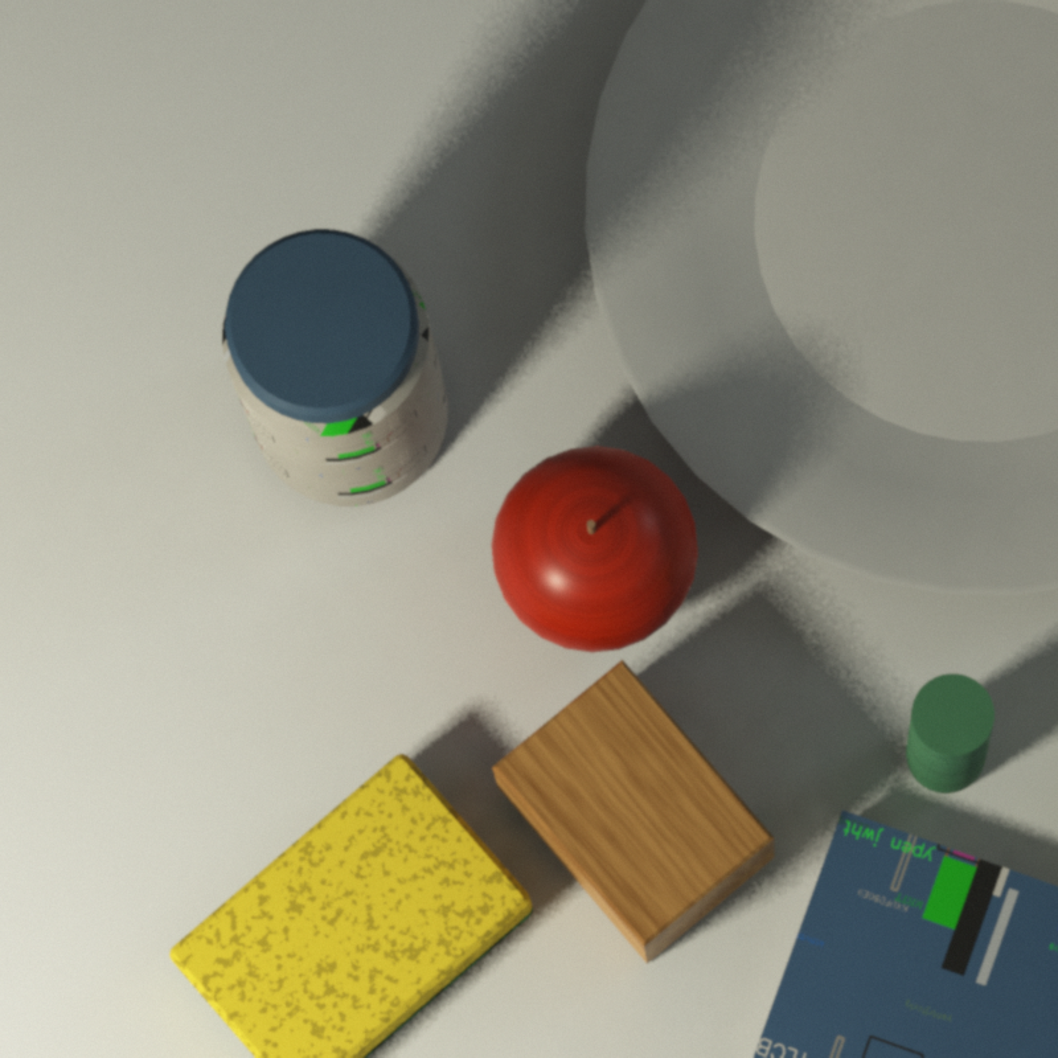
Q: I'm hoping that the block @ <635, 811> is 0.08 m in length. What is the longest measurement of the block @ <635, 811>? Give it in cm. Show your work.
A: Distance from the camera ~ 184.3 cm
Edge pixels: (554, 716), (715, 906)
Span in the image = sqrt((715 - 554)**2 + (906 - 716)**2) = 249 px
Focal length ~ 5880 px
Physical span = distance from the camera * span in the image / focal length = 184.3 * 249 / 5880 = 7.8 cm
